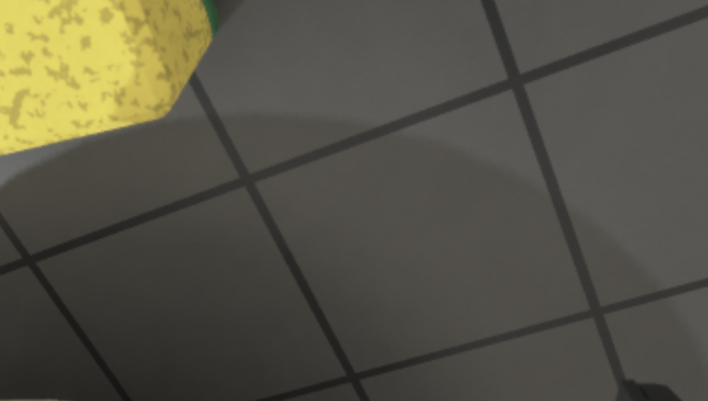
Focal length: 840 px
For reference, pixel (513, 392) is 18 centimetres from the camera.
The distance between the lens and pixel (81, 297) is 17.4 centimetres.
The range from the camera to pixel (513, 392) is 18 centimetres.
